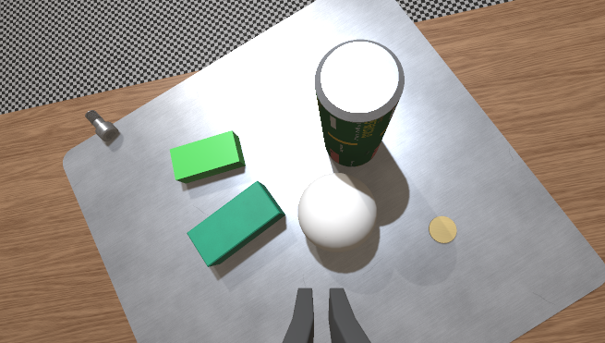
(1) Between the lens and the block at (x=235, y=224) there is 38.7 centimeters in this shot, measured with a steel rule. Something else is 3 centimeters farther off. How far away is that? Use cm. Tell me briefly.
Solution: It works out to 41.7 centimeters.
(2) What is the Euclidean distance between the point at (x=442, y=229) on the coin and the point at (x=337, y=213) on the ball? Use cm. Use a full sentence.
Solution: The 3D distance between the point at (x=442, y=229) on the coin and the point at (x=337, y=213) on the ball comes to 15.7 centimeters.
